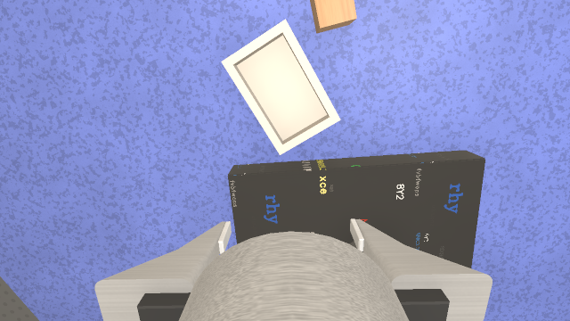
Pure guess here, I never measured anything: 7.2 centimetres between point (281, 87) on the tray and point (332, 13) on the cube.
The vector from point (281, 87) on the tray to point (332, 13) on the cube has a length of 8 centimetres.
